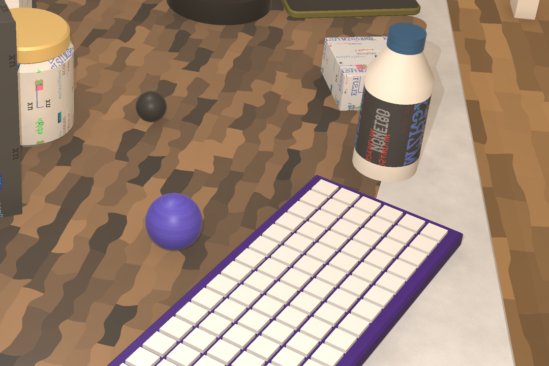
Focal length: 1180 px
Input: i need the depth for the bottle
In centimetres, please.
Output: Around 94 centimetres.
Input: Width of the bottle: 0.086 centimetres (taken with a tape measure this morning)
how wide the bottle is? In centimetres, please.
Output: About 5.4 centimetres, going by the photo. Is 0.086 centimetres a typo?
